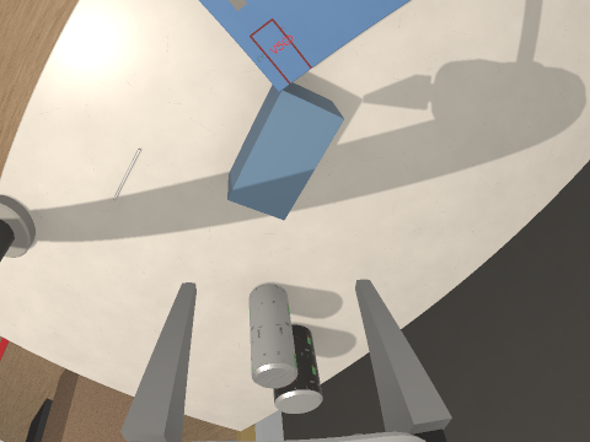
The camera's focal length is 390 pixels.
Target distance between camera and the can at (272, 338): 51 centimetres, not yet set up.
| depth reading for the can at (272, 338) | 43.5 centimetres |
